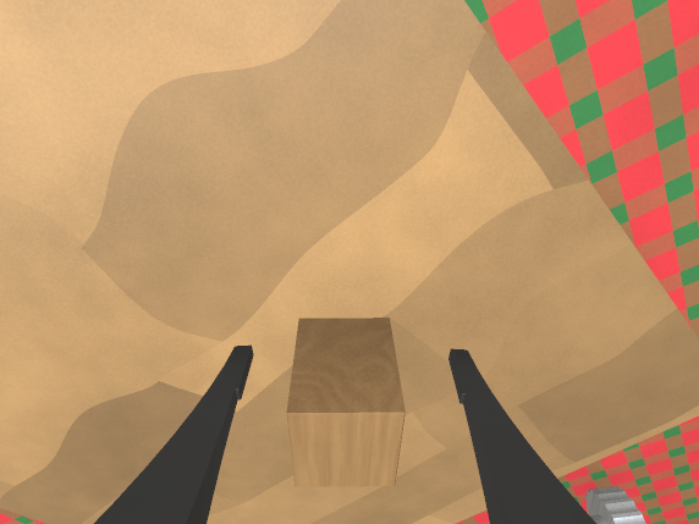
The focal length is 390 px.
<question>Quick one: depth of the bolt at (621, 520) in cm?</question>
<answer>18.7</answer>
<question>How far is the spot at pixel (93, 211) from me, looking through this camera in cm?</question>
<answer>11.9</answer>
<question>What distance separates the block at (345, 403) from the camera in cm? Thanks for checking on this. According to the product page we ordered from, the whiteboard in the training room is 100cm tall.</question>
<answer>11.2</answer>
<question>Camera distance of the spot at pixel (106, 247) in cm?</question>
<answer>12.6</answer>
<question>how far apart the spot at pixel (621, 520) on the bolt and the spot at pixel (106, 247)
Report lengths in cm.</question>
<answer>25.1</answer>
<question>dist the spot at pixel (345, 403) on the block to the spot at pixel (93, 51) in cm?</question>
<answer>11.2</answer>
